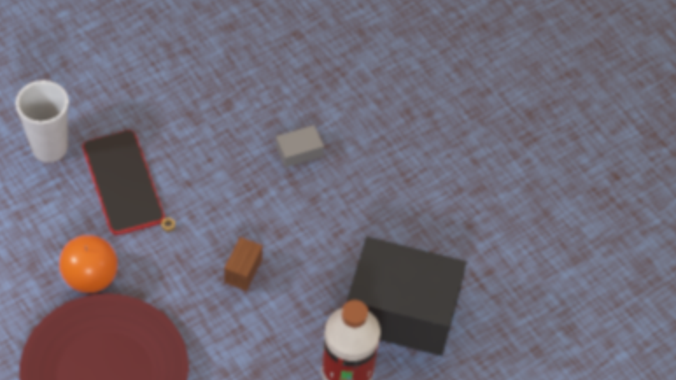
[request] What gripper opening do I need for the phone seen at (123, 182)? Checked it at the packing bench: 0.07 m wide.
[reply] 0.07 m wide.
